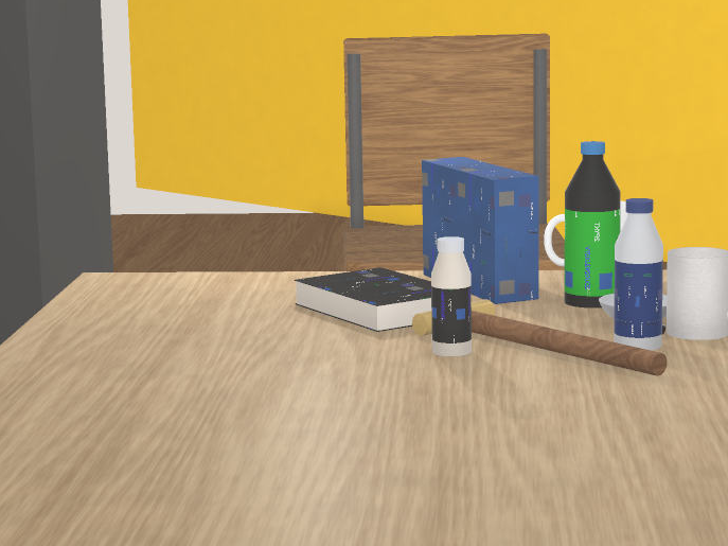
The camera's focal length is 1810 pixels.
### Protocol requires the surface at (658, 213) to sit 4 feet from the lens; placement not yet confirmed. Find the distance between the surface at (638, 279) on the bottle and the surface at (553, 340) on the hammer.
0.4 feet

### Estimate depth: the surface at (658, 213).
18.7 feet

